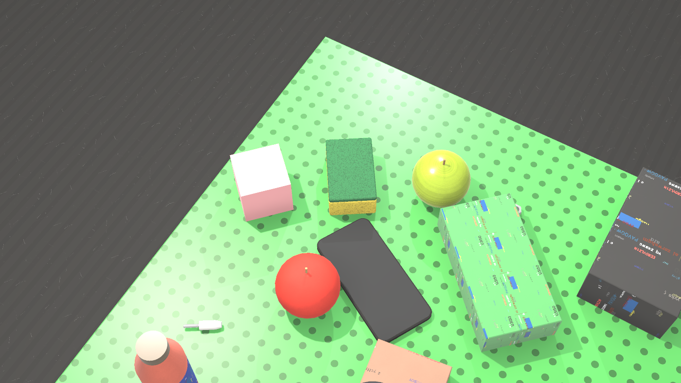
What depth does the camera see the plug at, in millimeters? around 963 millimeters
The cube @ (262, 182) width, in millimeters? around 60 millimeters
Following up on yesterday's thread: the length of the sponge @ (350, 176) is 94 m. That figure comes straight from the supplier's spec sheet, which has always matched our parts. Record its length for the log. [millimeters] That 94 m doesn't fit this picture. I'd estimate 94 millimeters.
